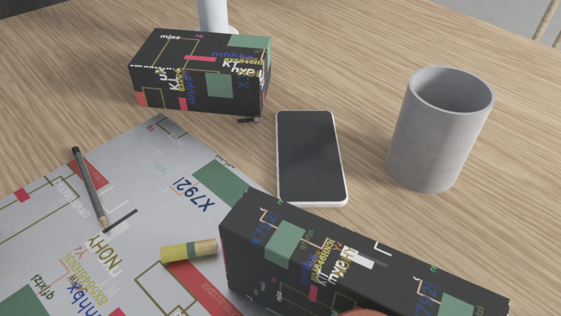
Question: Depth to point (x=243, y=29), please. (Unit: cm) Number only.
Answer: 67.3

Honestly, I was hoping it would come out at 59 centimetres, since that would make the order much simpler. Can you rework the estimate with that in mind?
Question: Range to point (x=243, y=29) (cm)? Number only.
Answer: 67.3

